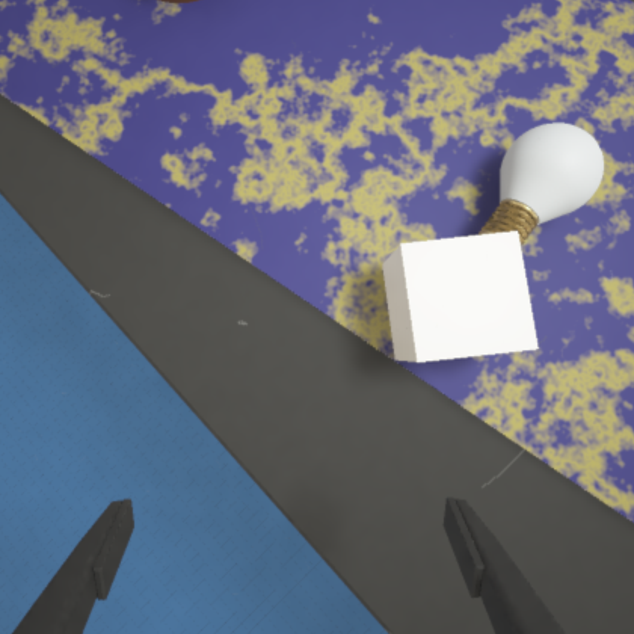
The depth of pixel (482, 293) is 6.9 inches.
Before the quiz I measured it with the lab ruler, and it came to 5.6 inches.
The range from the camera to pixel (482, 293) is 5.6 inches.
